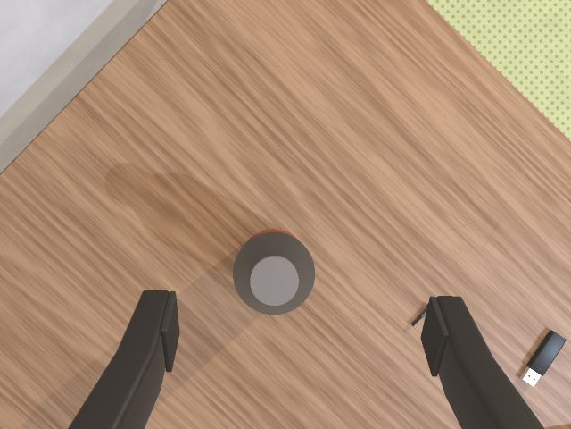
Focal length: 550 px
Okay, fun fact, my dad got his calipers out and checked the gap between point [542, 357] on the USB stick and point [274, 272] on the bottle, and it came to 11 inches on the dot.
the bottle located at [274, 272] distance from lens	13 inches
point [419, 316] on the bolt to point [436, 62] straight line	9 inches
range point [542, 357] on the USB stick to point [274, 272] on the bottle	11 inches
